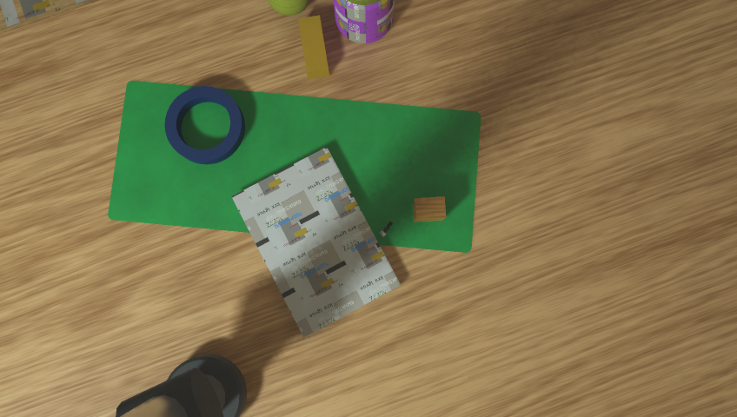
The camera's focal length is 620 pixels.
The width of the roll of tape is 11.4 centimeters.
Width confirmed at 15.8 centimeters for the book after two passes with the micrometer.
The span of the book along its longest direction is 23.3 centimeters.
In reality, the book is 15.8 centimeters wide.
